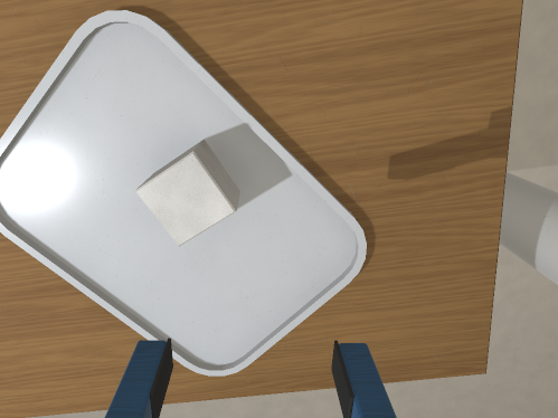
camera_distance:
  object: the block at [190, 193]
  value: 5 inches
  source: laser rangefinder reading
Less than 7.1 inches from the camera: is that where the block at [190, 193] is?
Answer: Yes
